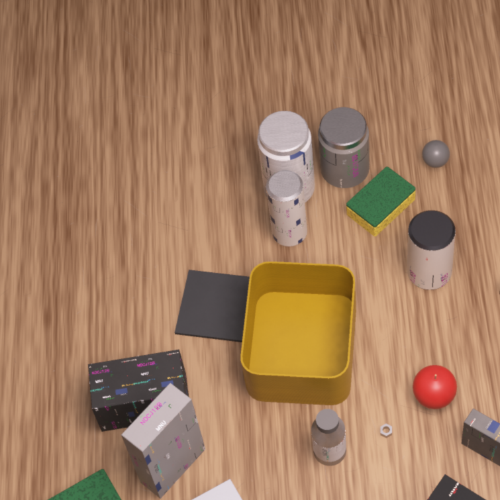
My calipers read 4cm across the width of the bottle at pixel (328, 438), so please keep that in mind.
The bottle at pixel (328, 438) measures 4cm across.
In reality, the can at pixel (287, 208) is 5cm wide.
